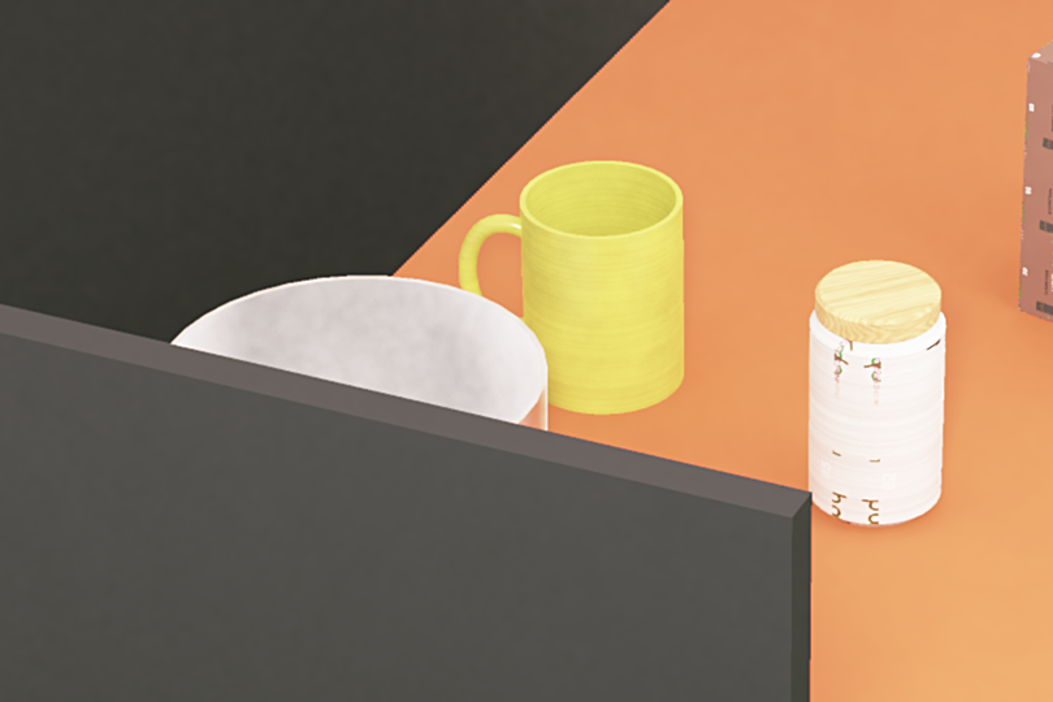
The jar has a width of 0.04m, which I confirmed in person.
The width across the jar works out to 0.04m.
